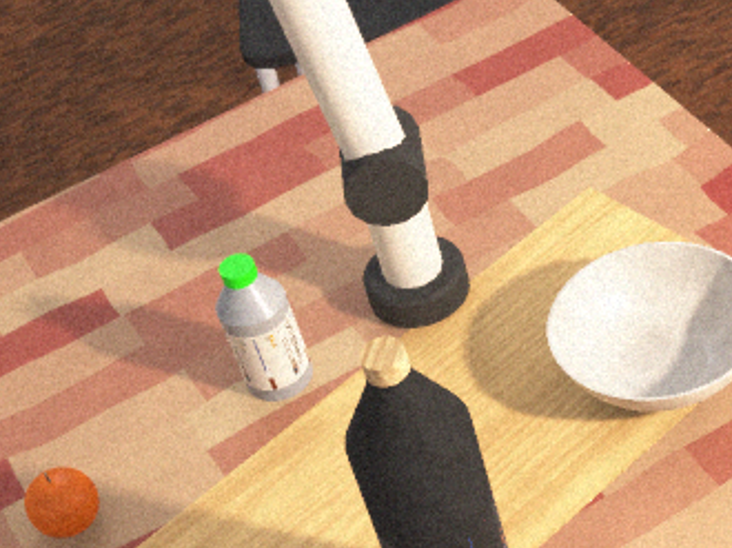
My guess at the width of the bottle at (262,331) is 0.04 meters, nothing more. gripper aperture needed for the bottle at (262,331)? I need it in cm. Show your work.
Depth ≈ 145.9 cm
Opposite edges: (229, 339), (290, 314)
Size in the image = sqrt((290 - 229)^2 + (339 - 314)^2) = 66 px
Focal length ≈ 1700 px
True size = depth * size in the image / focal length = 145.9 * 66 / 1700 = 5.7 cm
